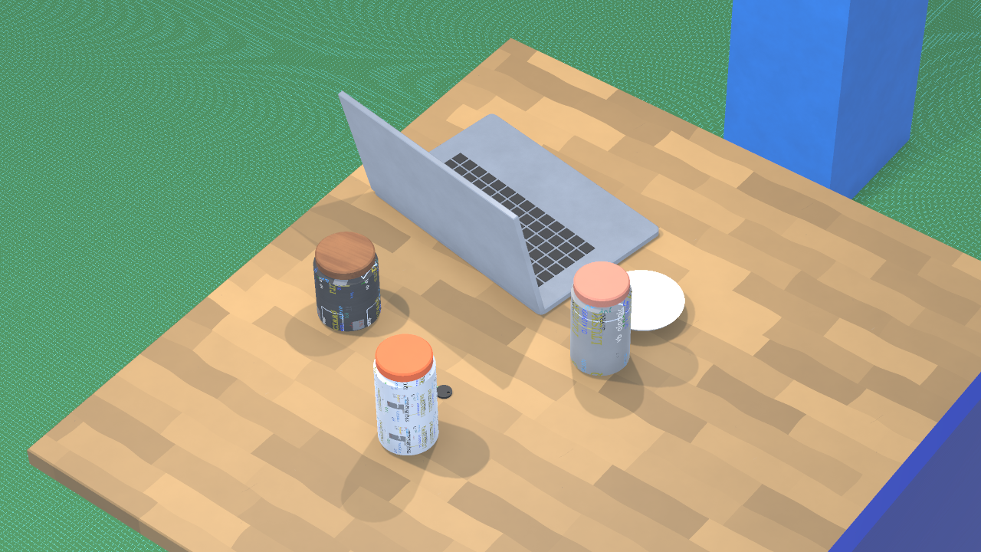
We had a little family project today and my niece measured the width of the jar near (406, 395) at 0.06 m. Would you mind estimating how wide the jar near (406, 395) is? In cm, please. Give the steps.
Actual span ≈ 6.0 cm (from the question)
Answer: 6.0 cm
